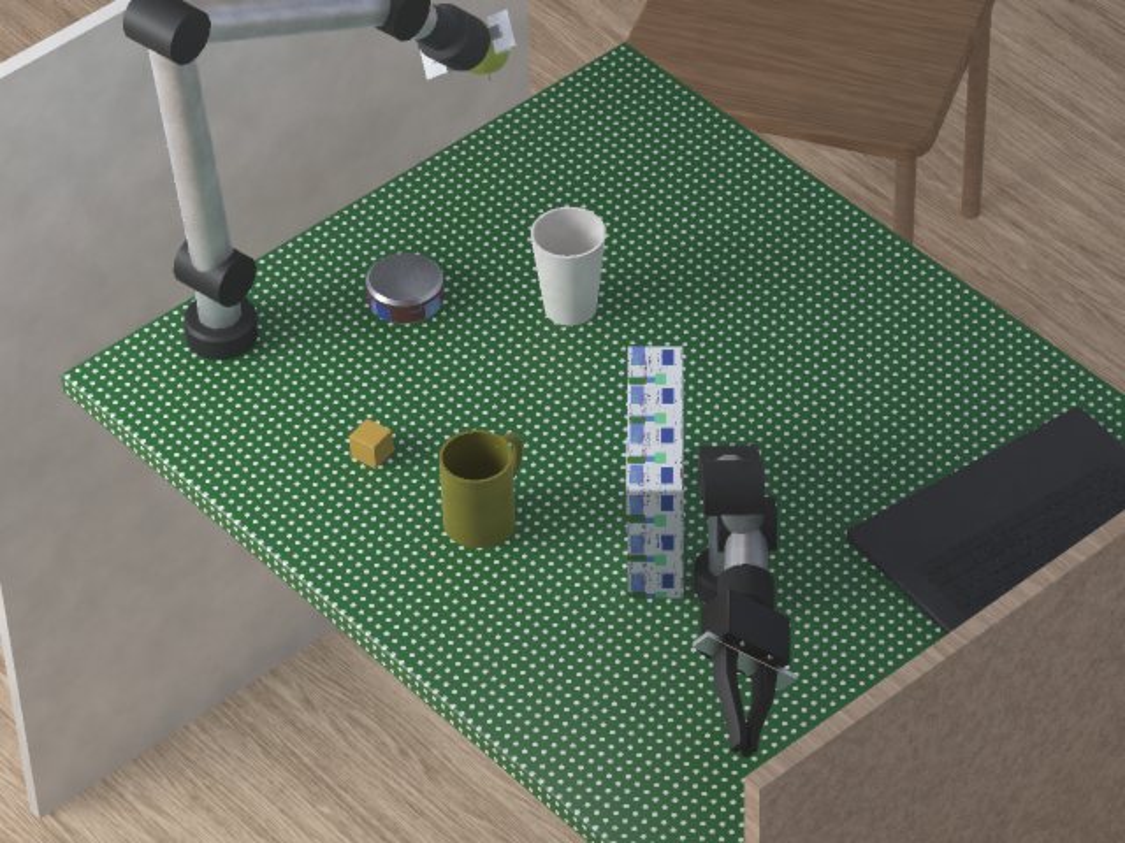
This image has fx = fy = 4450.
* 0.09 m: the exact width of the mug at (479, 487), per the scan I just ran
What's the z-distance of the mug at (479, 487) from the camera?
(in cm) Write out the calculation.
Real size: about 9.0 cm (from the question)
Endpoints: (442, 489), (512, 489)
Size in the image = 512 - 442 = 70 px
Depth = focal length * real size / size in the image = 4450 * 9.0 / 70 = 572.1 cm
